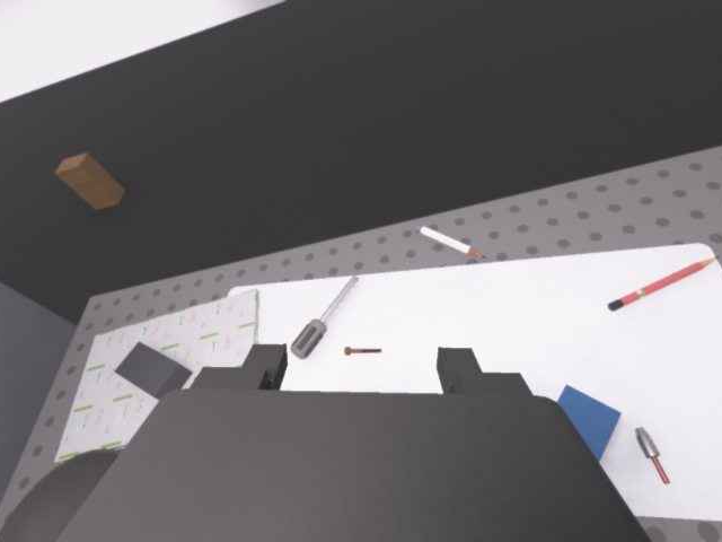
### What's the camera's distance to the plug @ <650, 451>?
288mm

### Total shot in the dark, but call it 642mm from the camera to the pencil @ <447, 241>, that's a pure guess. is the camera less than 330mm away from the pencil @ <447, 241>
No

